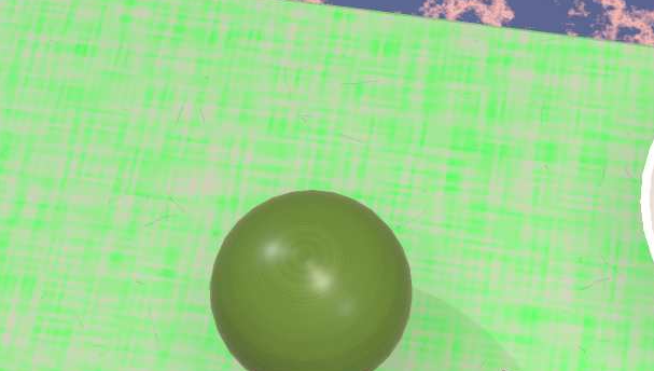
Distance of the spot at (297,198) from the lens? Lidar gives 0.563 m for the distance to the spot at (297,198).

0.563 m

